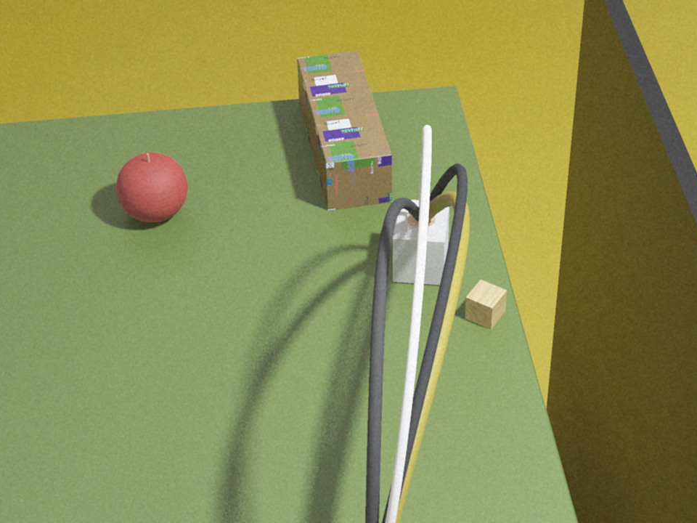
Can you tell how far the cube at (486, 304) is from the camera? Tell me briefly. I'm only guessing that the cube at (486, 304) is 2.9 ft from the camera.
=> Around 5.1 ft.
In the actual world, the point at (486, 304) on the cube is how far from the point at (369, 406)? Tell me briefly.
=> roughly 1.2 ft
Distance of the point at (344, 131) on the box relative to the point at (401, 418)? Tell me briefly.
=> Just about 1.8 ft.
